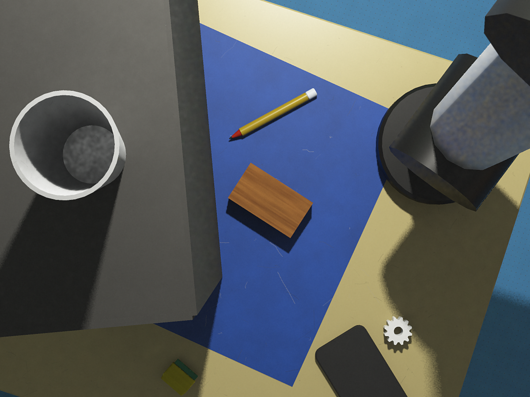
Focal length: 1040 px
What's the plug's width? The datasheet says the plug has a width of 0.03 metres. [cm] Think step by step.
Real size ~ 3.0 cm (given)
So the width is 3.0 cm.
